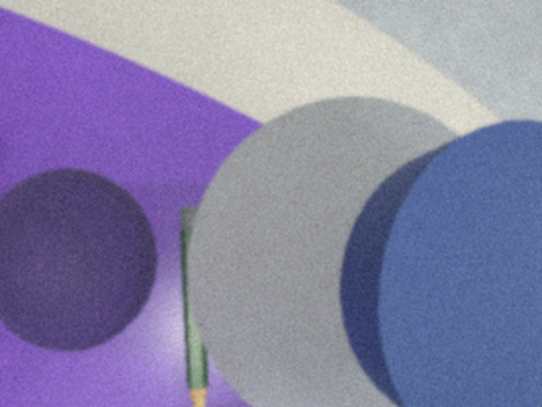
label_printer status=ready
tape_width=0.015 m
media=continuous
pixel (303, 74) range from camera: 0.223 m
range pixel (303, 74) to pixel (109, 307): 0.133 m
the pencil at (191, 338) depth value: 0.197 m
